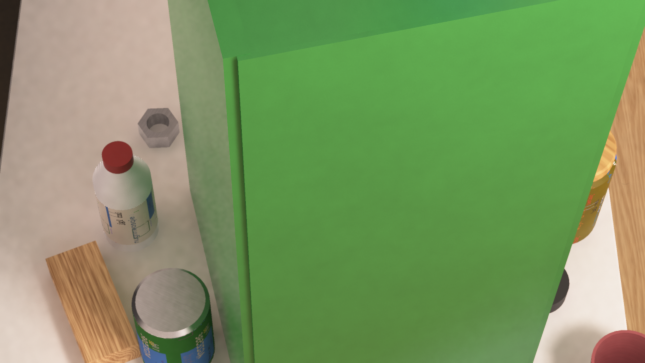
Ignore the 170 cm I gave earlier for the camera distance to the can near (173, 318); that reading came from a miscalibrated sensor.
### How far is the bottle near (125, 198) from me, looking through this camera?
143.9 cm or so.

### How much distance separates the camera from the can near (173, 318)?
Roughly 136.5 cm from the viewpoint.

